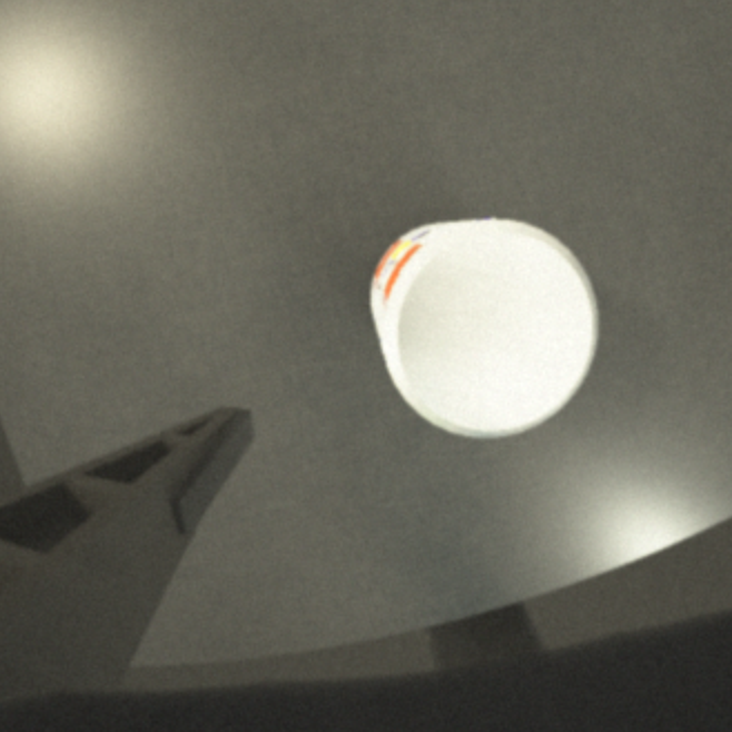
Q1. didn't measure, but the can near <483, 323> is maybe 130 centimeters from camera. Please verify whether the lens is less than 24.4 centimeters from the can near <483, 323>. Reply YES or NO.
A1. YES.

